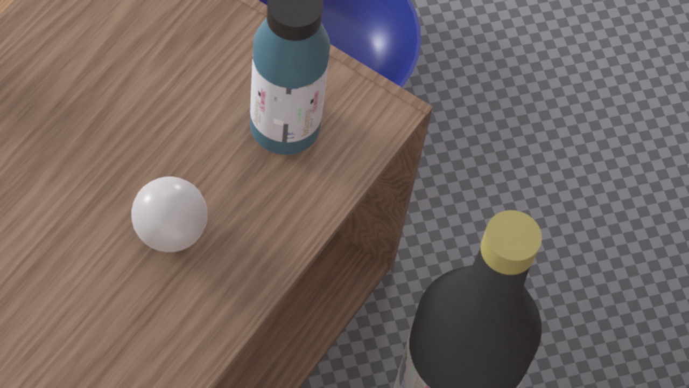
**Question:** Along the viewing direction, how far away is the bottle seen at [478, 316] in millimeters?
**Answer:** 823 mm

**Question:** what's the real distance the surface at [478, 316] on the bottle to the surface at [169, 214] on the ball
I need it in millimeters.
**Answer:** 183 mm

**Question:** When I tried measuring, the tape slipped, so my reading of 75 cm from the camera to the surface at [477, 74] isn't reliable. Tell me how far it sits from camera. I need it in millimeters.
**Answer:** 1184 mm

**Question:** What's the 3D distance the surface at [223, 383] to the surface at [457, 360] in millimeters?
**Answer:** 241 mm

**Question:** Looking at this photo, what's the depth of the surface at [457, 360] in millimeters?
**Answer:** 847 mm

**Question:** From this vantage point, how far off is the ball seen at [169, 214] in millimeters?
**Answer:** 806 mm

